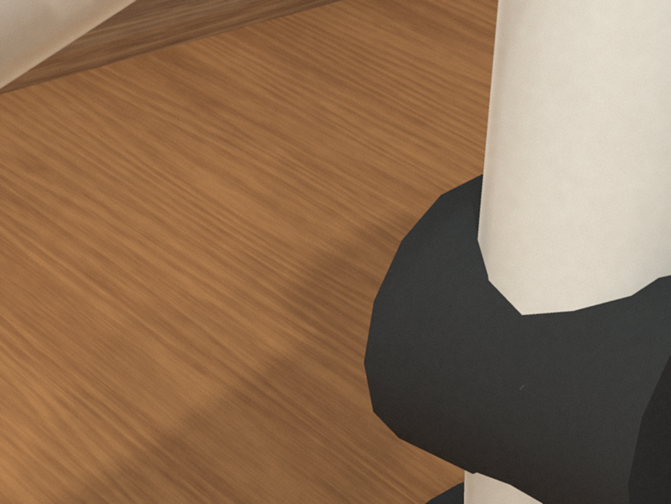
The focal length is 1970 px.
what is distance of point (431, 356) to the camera 25.7 in
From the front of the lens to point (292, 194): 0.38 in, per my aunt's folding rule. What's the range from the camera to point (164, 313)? 37.3 in
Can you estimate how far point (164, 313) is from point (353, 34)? 14.7 in
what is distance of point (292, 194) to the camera I think there's been a mix-up: it looks like 41.8 in, not 0.38 in.
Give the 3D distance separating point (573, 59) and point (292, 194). 18.8 in
